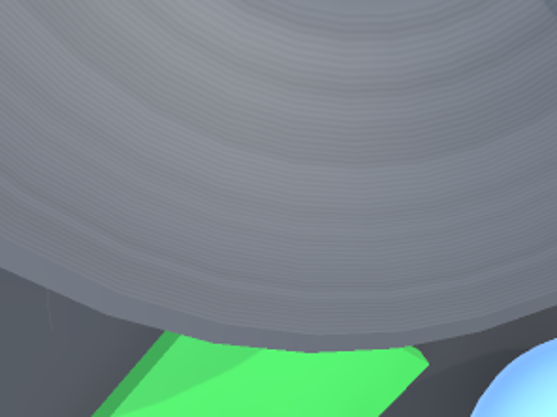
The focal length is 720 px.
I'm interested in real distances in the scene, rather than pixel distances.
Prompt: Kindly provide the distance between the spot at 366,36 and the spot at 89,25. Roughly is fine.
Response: 0.04 meters

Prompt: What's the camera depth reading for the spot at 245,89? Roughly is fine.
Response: 0.1 meters

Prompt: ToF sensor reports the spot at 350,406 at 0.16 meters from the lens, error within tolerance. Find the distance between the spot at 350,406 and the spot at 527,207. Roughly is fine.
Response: 0.07 meters

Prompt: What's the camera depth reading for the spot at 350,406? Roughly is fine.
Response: 0.16 meters

